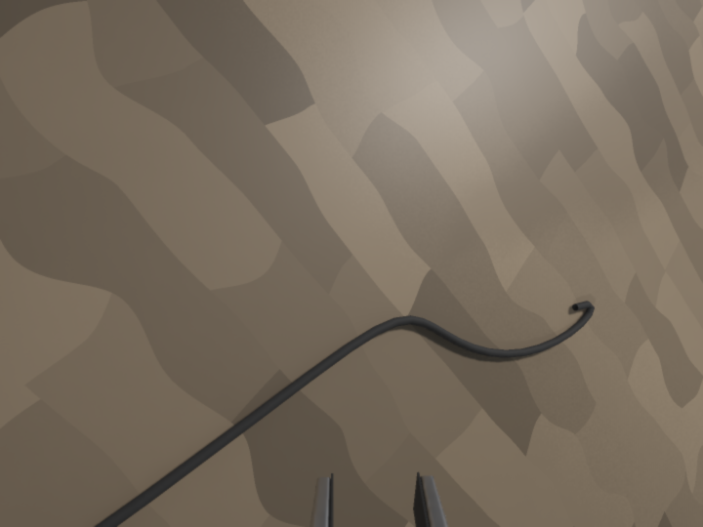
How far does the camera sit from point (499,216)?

27.6 cm.

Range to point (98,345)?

16.9 cm.

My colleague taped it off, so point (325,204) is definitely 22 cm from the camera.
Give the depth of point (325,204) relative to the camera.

22 cm.

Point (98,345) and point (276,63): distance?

13.7 cm.

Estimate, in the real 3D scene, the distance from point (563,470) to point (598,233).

15.2 cm.

